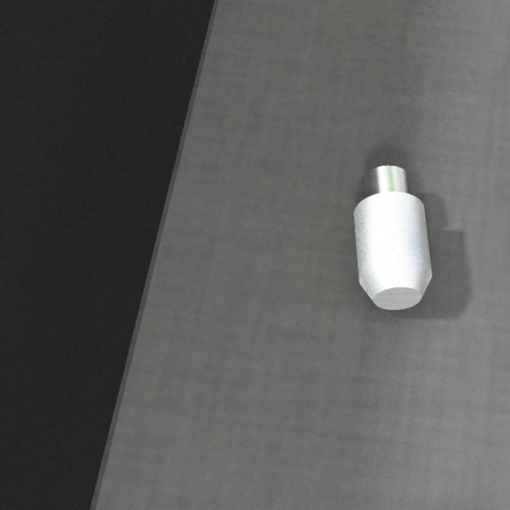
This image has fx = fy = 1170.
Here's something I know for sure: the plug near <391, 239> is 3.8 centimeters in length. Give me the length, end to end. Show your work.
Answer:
Actual size: about 3.8 cm (from the question)
So the length is 3.8 cm.
